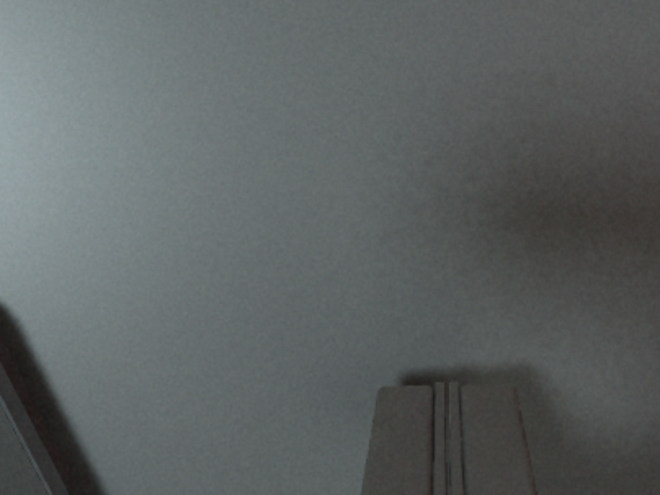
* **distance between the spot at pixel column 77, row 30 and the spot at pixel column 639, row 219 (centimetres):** 10.6
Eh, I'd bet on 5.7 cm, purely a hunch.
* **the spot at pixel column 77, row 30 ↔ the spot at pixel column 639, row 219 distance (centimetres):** 10.6
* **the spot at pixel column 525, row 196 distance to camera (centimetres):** 13.2
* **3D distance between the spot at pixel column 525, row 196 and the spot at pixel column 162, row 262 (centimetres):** 6.5
